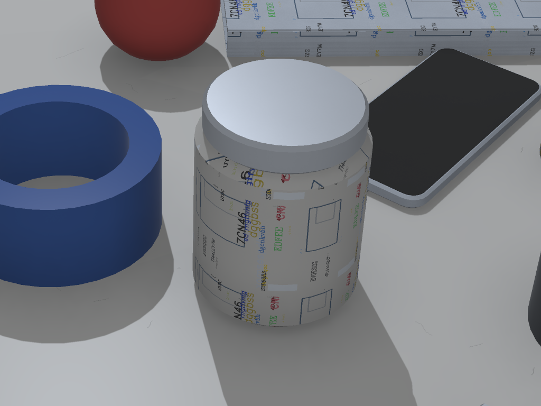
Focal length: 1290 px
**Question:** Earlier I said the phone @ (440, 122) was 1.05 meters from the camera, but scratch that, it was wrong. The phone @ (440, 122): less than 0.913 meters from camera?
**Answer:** yes

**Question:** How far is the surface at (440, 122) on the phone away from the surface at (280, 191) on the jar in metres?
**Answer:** About 0.214 meters, straight-line.

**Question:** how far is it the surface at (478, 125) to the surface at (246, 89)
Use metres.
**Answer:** The distance is about 0.209 meters.

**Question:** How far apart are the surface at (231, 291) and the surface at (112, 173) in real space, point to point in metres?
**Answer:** Looks like 0.084 meters.

